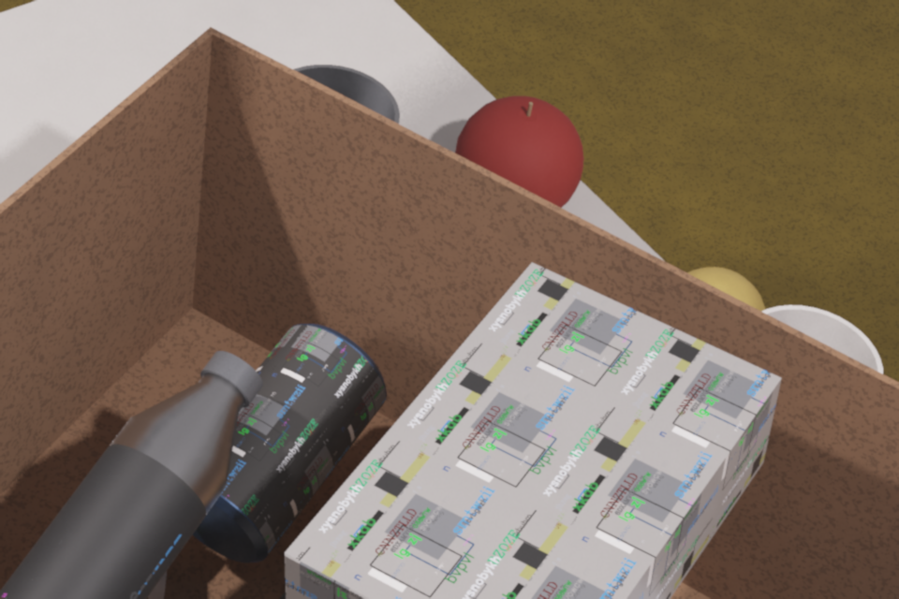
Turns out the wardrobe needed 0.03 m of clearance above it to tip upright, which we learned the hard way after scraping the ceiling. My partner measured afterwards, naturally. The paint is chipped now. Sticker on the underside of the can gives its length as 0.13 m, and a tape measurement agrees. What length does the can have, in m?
0.13

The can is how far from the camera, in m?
1.135

